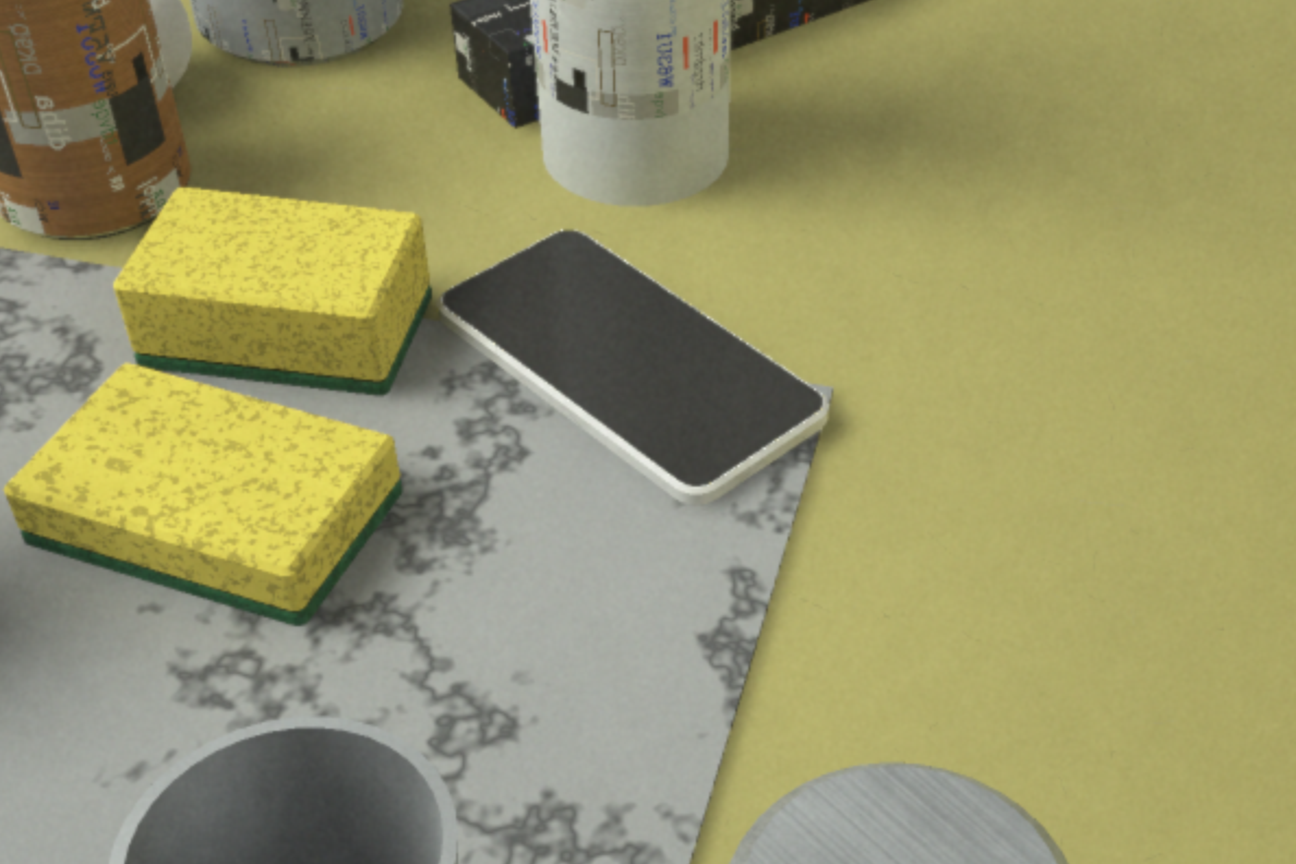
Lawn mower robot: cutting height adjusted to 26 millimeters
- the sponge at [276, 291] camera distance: 592 millimeters
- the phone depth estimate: 618 millimeters
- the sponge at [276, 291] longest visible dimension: 101 millimeters
